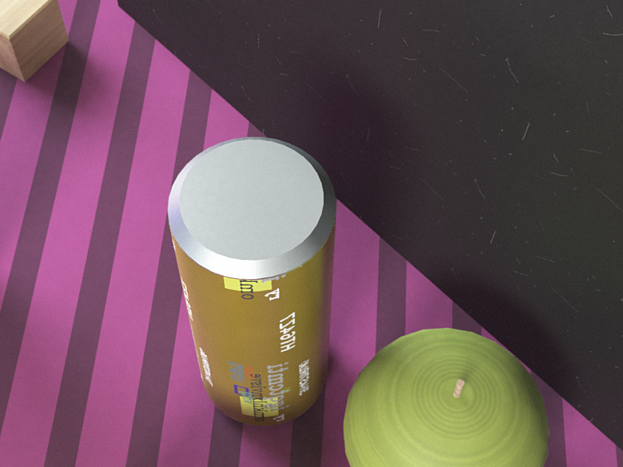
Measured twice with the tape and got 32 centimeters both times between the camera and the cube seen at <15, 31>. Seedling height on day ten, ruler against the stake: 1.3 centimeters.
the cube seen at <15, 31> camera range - 32 centimeters
